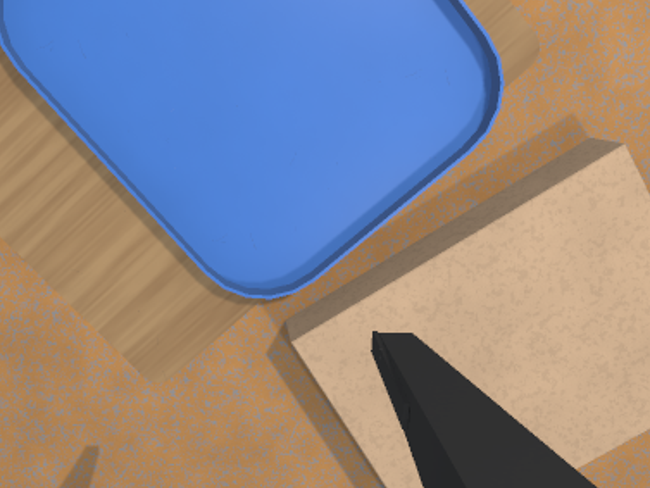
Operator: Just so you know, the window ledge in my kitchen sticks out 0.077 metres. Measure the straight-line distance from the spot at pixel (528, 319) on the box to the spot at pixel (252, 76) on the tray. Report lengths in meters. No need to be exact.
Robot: 0.22
